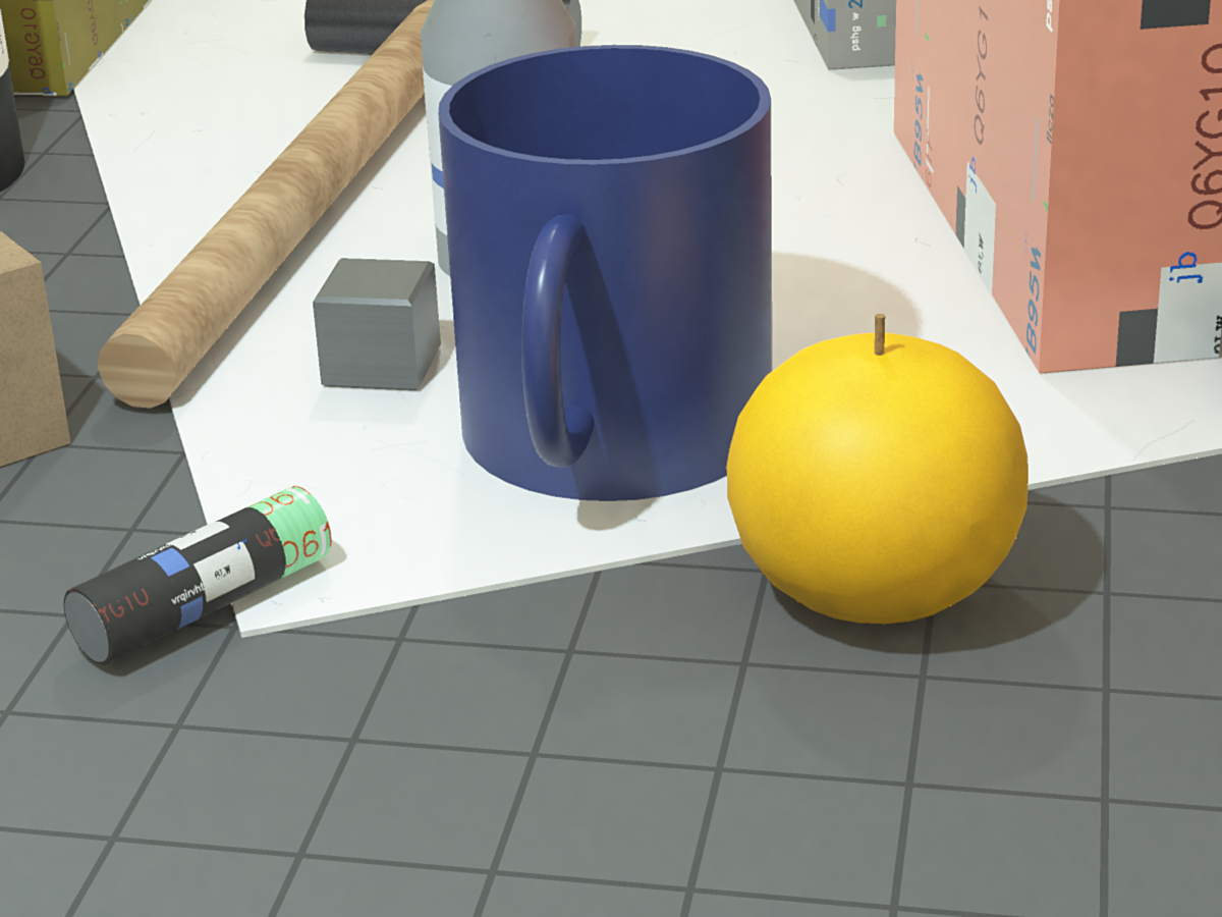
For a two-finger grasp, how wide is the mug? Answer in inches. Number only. 3.5
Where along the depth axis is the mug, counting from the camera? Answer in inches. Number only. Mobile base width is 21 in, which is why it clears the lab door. 25.1
